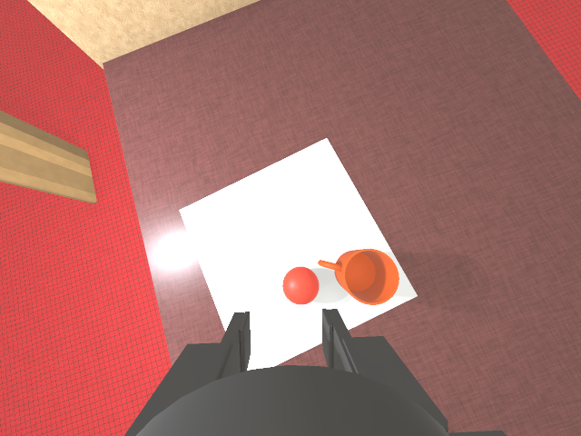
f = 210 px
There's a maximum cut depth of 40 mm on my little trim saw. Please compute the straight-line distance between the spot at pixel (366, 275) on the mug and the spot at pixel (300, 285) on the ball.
139 mm
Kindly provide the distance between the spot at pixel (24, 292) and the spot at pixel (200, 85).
1895 mm
